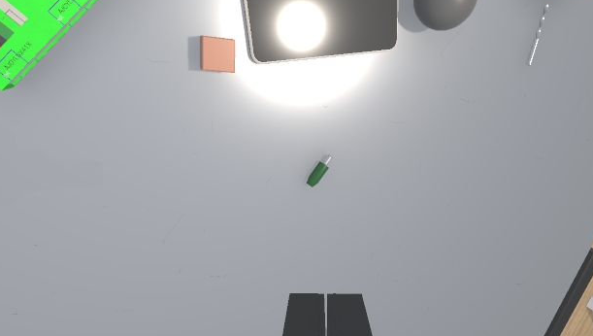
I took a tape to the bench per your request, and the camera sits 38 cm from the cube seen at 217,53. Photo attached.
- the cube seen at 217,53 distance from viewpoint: 38 cm.
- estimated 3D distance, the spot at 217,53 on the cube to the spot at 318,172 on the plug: 19.1 cm.
